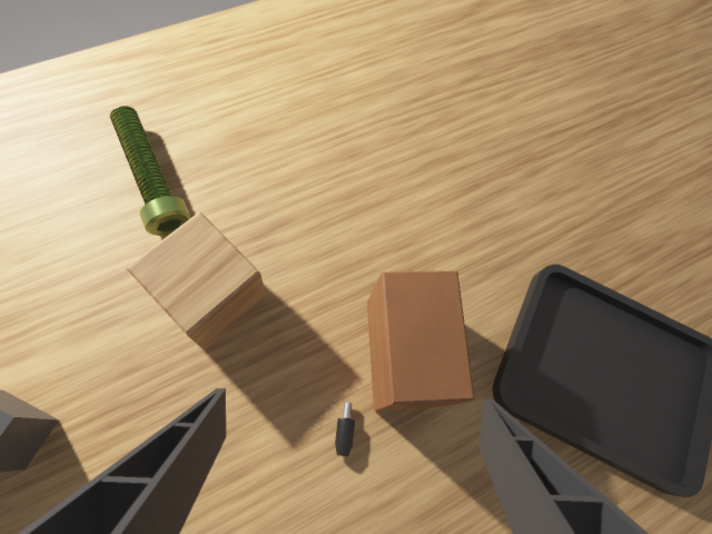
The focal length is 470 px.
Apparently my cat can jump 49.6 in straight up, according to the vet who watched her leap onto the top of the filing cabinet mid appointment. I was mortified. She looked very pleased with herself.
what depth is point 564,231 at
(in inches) about 15 in
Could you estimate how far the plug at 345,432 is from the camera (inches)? about 11.9 in
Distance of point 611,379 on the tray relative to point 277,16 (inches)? about 15.9 in
